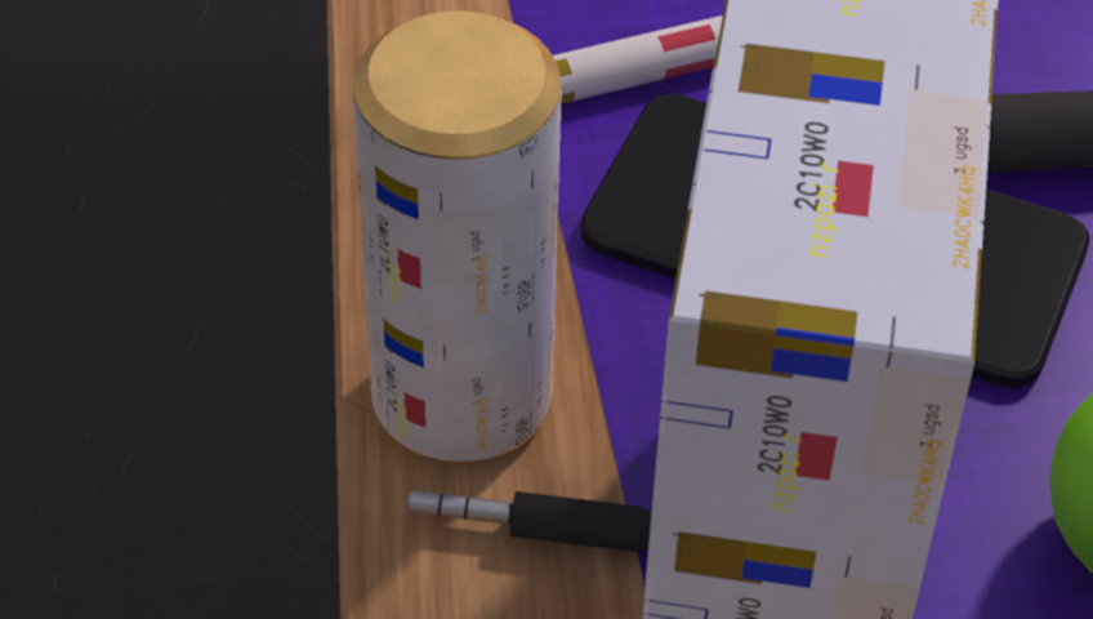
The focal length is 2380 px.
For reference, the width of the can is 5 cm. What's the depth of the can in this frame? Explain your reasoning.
Actual size = 5.0 cm (your figure)
Opposite edges: (362, 237), (556, 237)
Size in the image = 556 - 362 = 194 px
Depth = focal length * actual size / size in the image = 2380 * 5.0 / 194 = 61.3 cm
